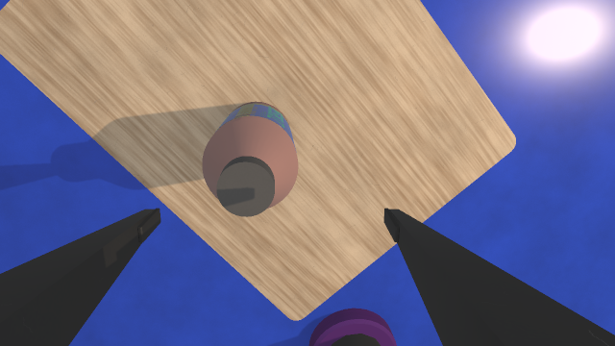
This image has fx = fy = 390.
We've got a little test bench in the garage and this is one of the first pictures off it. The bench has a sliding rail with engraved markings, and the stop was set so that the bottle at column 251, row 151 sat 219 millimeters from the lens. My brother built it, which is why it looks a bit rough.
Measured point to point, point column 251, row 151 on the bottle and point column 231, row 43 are 144 millimeters apart.
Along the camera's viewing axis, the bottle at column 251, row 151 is 219 millimeters out.
